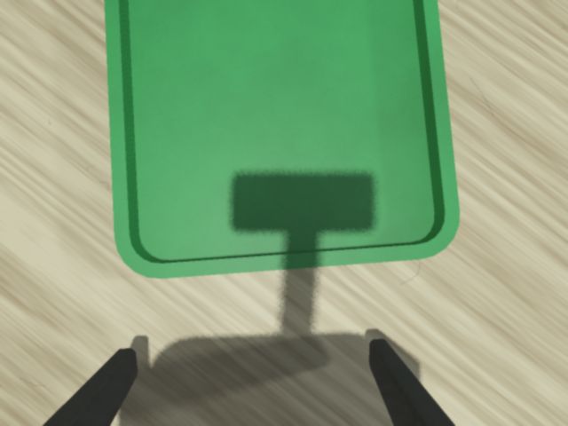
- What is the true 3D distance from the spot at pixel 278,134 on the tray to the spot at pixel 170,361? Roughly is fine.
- 12 centimeters.
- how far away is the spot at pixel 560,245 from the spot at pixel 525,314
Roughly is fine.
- 4 centimeters.
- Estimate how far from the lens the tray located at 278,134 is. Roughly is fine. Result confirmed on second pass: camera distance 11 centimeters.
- 11 centimeters.
